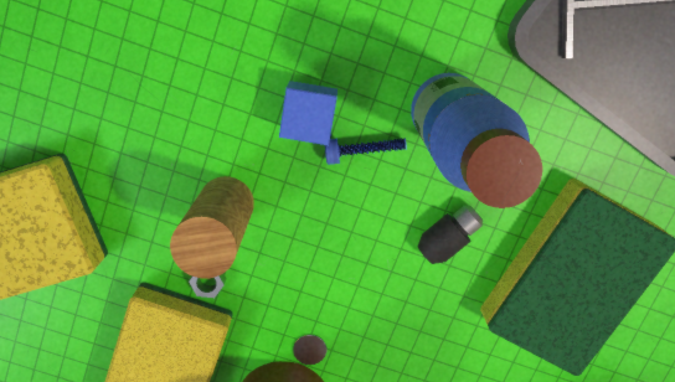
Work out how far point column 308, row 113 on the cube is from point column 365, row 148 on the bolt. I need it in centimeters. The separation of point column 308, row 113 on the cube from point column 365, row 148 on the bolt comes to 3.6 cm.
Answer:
3.6 cm
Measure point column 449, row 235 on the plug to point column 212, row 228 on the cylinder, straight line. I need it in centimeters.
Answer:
About 11.5 cm
